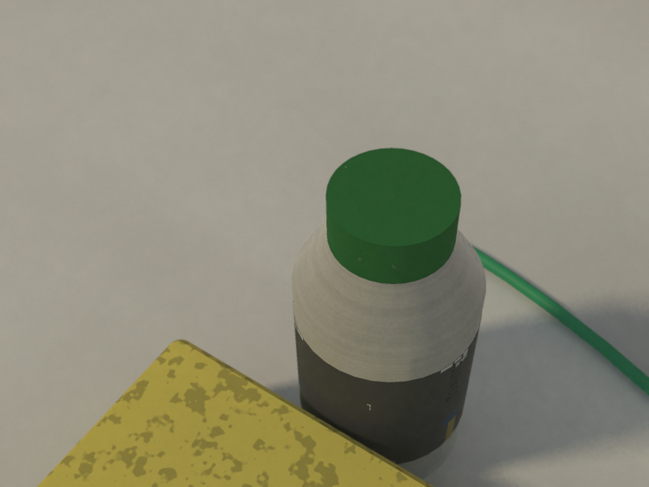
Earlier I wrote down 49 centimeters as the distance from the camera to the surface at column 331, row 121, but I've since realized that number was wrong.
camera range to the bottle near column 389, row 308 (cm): 20.2
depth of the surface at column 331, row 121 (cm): 35.9
